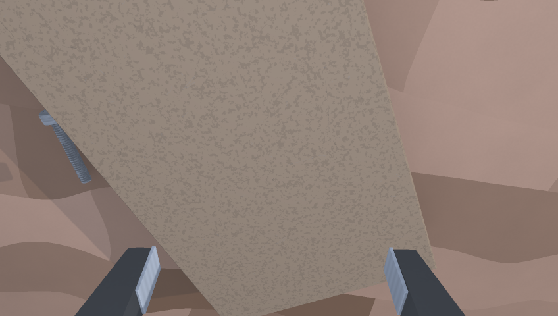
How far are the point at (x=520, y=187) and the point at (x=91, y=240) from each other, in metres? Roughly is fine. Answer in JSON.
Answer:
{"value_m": 0.23}
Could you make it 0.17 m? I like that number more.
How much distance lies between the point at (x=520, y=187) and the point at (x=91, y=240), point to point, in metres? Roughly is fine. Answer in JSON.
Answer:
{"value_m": 0.23}
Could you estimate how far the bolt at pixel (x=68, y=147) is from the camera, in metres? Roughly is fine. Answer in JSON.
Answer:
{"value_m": 0.16}
